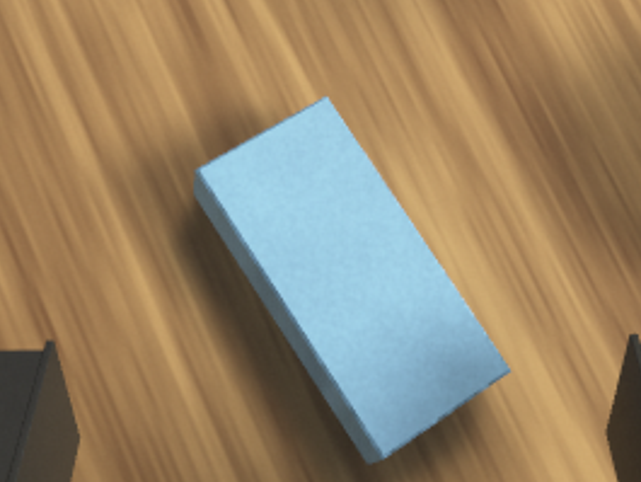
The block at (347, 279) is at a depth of 13 cm.
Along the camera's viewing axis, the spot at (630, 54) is 16 cm out.
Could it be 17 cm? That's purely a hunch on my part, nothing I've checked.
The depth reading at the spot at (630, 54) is 16 cm.
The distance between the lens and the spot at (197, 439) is 13 cm.
